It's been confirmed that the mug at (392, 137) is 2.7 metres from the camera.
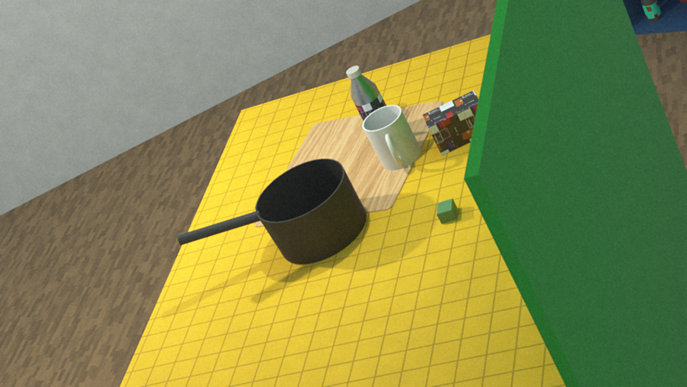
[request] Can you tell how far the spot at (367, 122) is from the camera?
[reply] 2.76 metres
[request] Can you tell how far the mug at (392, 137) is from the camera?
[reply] 2.7 metres
